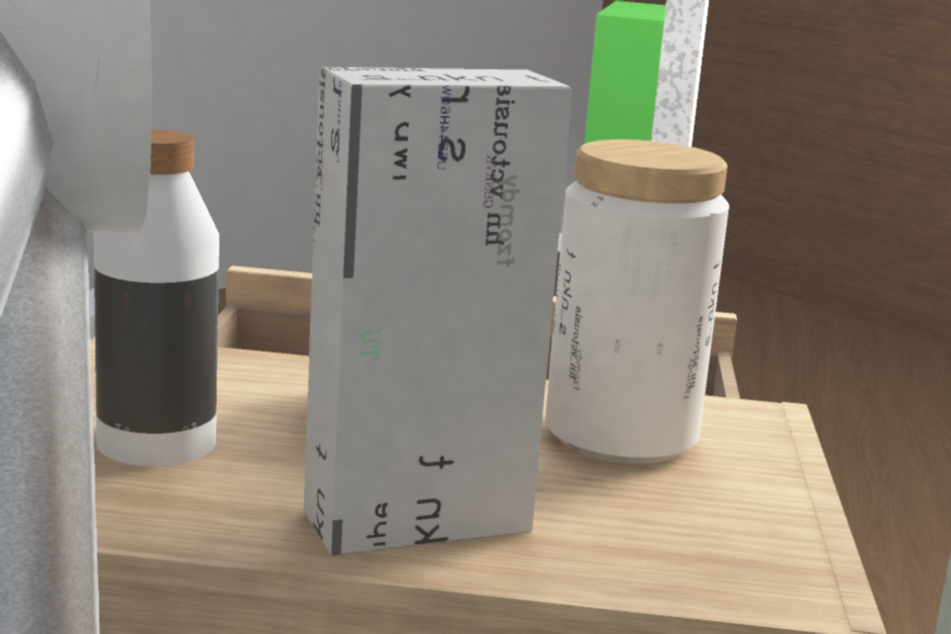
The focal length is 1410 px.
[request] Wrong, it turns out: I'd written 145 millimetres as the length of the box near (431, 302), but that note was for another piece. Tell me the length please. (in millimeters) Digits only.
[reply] 183
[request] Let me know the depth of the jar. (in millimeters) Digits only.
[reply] 614
